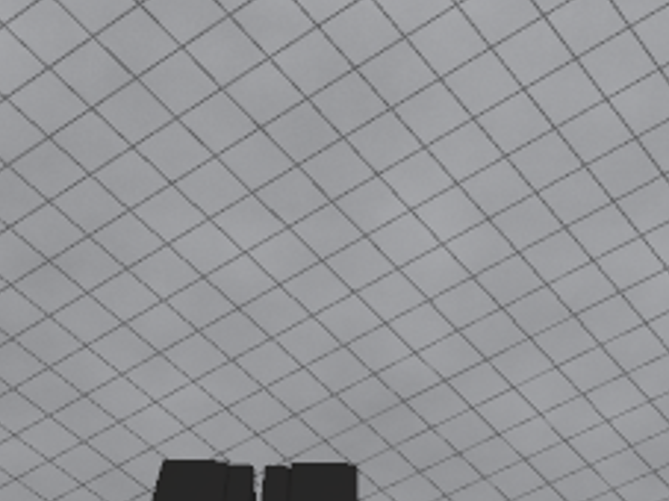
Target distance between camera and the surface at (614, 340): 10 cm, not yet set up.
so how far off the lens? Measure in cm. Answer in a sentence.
Seen from the camera, the surface at (614, 340) lies at a depth of 37 cm.

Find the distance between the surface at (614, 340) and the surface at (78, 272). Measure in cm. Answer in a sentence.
The surface at (614, 340) and the surface at (78, 272) are 15.5 cm apart.

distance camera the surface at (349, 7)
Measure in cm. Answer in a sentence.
The scene depth at the surface at (349, 7) is 29.7 cm.

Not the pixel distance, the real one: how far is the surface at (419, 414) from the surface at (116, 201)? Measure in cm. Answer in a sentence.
The direct distance between the surface at (419, 414) and the surface at (116, 201) works out to 11.8 cm.

